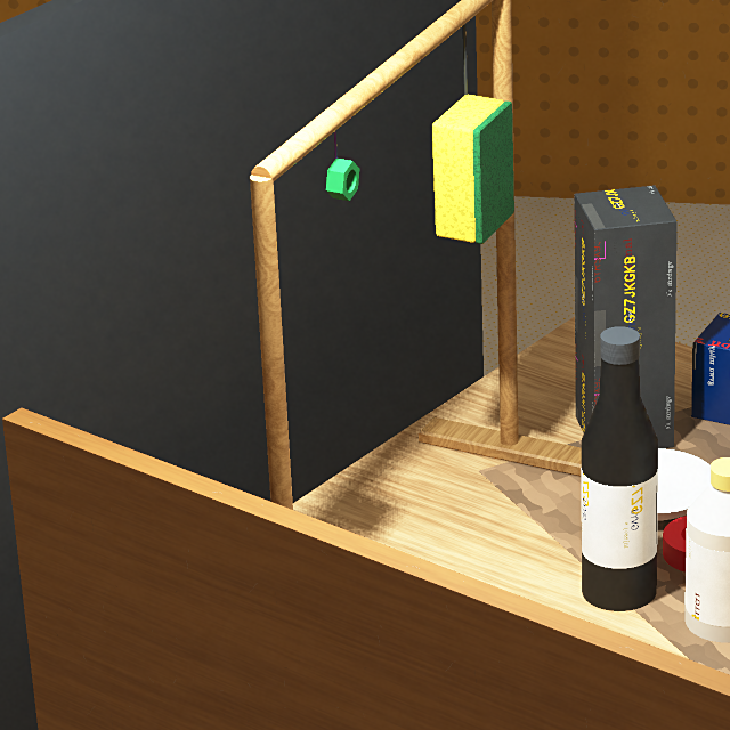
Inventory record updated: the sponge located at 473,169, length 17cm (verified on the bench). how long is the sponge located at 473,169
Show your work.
Actual size = 17.0 cm (from the question)
No estimate is needed, so the answer is 17.0 cm.
